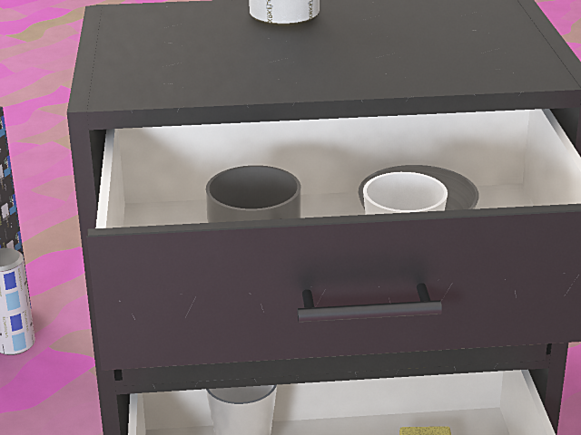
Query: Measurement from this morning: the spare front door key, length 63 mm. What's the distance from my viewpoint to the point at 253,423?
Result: I'd estimate 1296 mm.
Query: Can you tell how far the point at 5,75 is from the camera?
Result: That's 2342 mm.
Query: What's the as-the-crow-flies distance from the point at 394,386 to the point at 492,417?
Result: They're about 121 mm apart.
